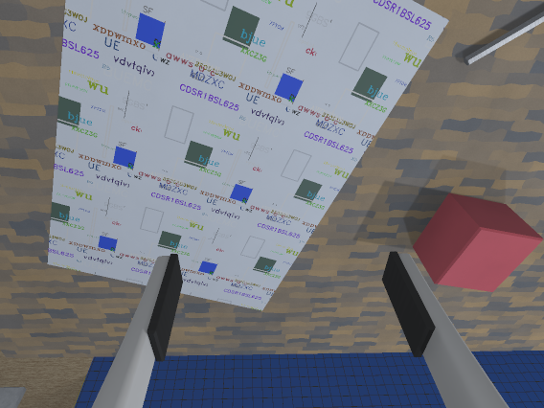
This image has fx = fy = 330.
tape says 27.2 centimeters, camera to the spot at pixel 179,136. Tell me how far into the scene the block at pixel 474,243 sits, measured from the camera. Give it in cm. 29.3 centimeters.
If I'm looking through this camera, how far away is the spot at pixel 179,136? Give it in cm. According to the information above, 27.2 centimeters.
